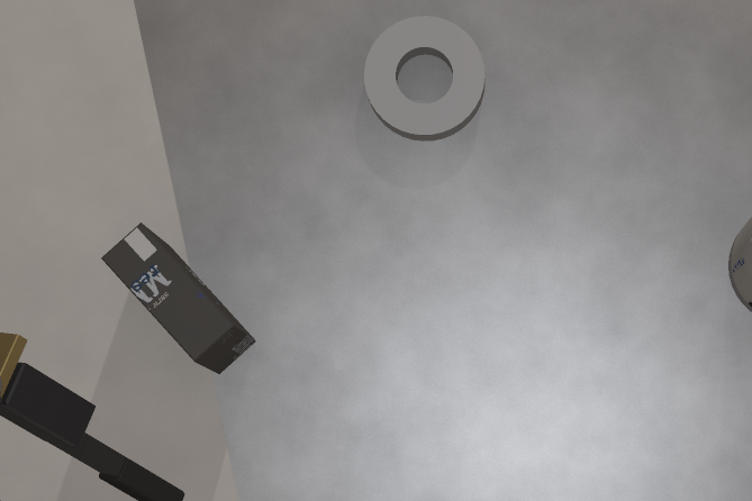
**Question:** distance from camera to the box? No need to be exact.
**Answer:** I'd estimate 105 centimeters.

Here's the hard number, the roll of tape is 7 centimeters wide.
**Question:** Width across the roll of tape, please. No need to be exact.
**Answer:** I'll go with the given 7 centimeters.

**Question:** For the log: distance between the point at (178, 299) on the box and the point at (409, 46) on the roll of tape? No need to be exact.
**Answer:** It comes to 21 centimeters.

